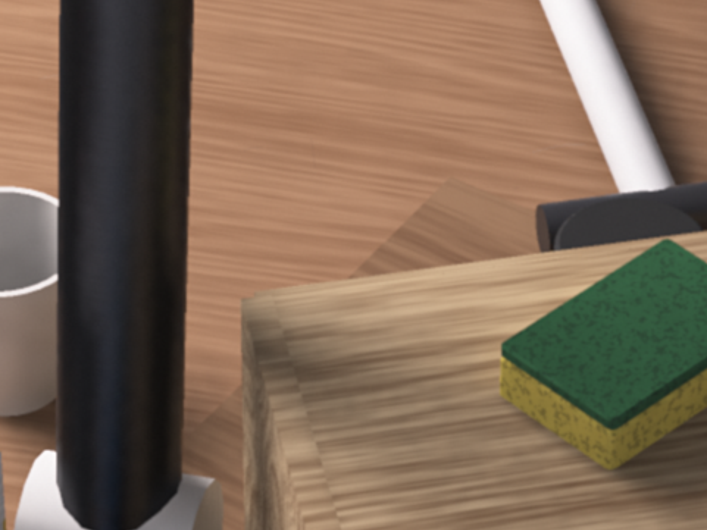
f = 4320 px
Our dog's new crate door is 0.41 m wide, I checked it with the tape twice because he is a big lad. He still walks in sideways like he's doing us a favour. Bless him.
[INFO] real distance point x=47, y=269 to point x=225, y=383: 0.09 m.
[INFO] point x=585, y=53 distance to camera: 2.05 m.
